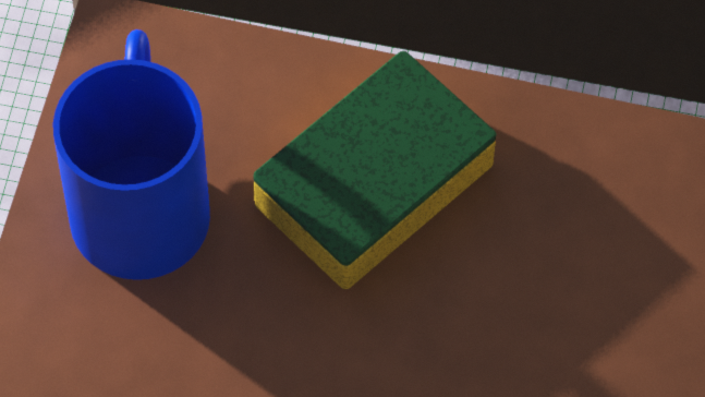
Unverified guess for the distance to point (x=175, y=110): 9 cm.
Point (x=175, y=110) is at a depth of 142 cm.
